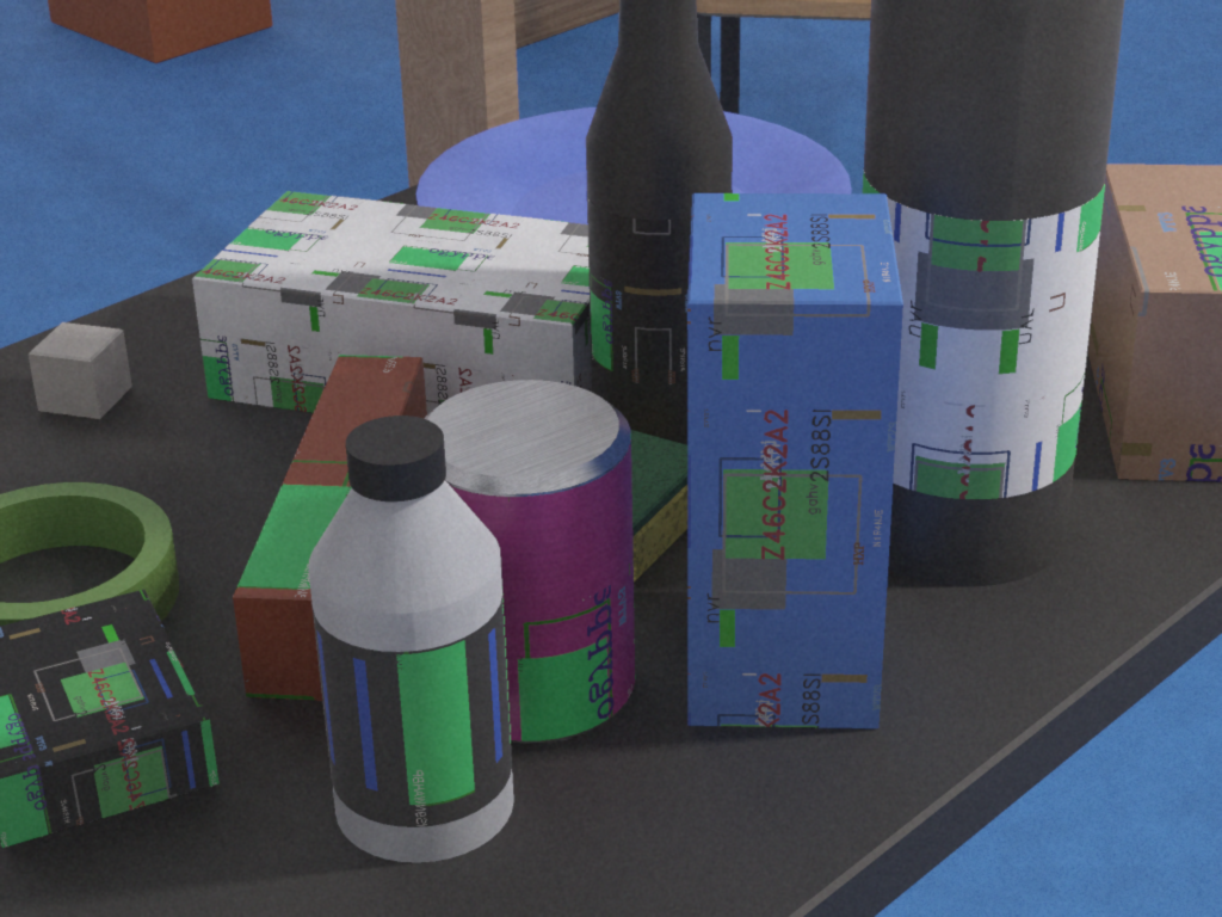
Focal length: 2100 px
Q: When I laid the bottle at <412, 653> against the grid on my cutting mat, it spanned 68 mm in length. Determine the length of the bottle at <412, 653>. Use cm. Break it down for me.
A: Real span = 6.8 cm (from the question)
No estimate is needed, so the answer is 6.8 cm.
